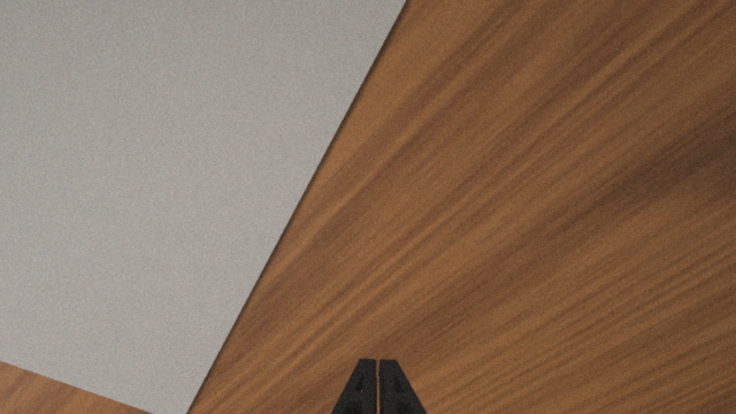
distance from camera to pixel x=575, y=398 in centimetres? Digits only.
24.4
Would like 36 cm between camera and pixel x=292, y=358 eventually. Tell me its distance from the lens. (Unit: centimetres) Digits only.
23.5
